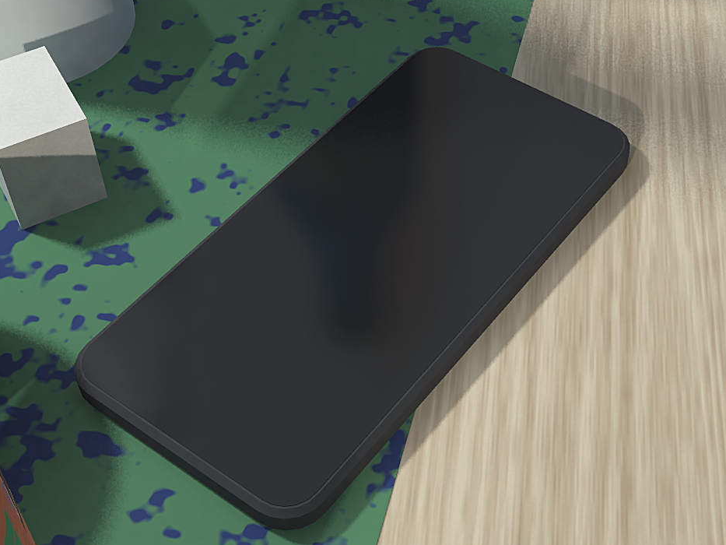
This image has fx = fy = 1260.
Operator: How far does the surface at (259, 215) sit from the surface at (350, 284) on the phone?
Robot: 3.3 centimeters
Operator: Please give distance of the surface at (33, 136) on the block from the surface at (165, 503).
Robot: 9.9 centimeters
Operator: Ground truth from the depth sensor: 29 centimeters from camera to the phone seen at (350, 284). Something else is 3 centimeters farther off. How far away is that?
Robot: 32 centimeters
